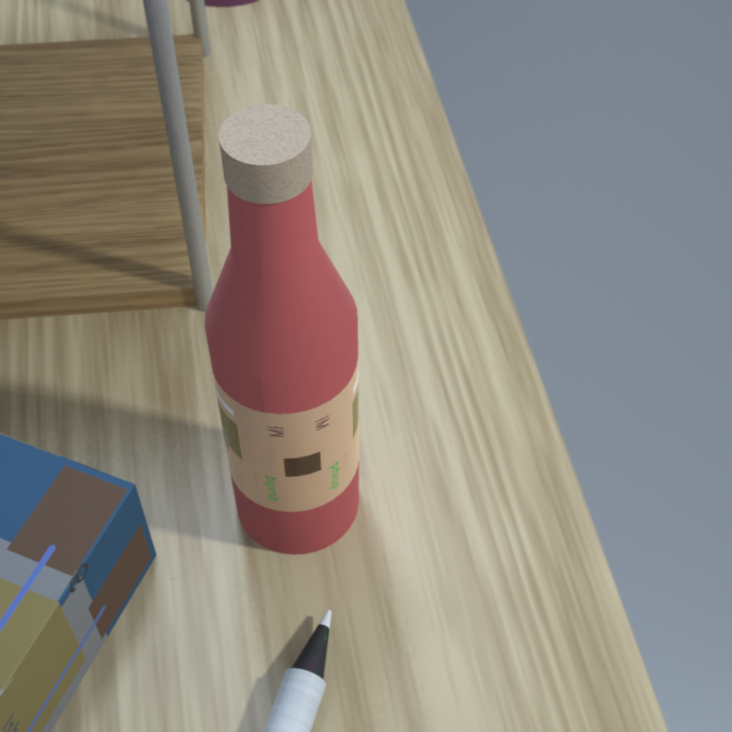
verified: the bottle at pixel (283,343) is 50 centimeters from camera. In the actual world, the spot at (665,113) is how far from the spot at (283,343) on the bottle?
Around 214 centimeters.
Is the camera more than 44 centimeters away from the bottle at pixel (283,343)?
Yep.
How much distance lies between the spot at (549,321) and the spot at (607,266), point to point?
Around 19 centimeters.
